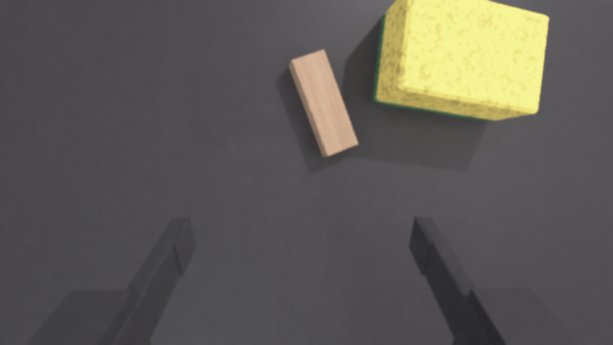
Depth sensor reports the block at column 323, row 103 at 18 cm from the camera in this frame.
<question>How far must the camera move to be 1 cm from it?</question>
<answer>17 cm</answer>
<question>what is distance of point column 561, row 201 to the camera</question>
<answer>22.7 cm</answer>
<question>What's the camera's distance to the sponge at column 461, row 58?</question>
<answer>16.7 cm</answer>
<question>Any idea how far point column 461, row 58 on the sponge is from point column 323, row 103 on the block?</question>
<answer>7.8 cm</answer>
